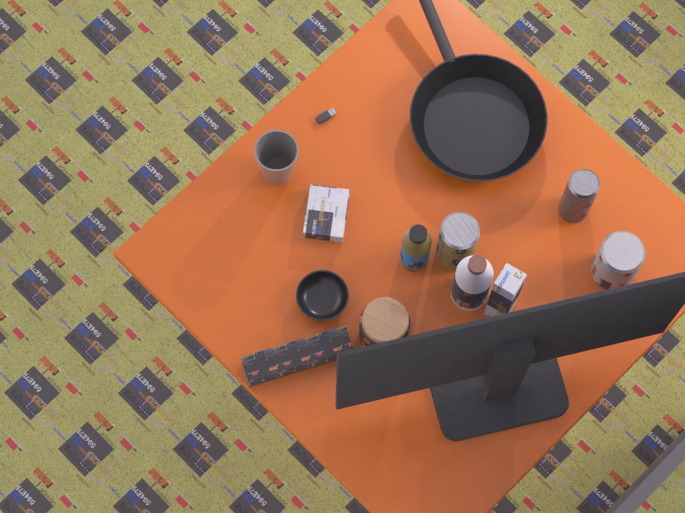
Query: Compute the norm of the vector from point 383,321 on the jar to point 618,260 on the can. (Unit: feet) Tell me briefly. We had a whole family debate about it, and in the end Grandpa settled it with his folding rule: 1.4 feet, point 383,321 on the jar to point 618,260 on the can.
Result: It comes to 1.4 feet.
